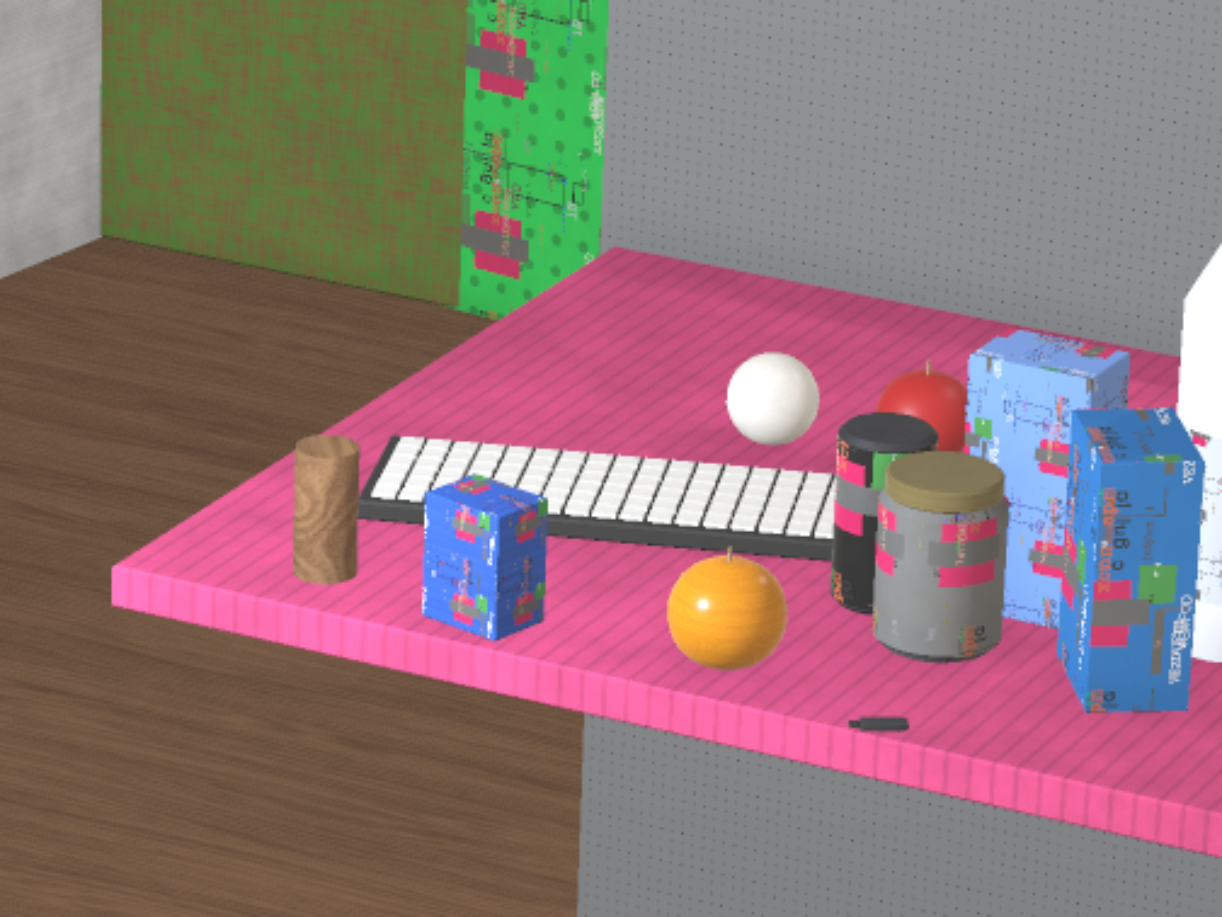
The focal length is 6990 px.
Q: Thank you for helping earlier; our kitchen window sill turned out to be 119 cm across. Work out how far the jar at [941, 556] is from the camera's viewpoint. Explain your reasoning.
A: Actual size ~ 8.3 cm
Edge pixels: (876, 553), (1004, 560)
Apparent size = sqrt((1004 - 876)**2 + (560 - 553)**2) = 128 px
Distance = focal length * actual size / apparent size = 6990 * 8.3 / 128 = 453.3 cm
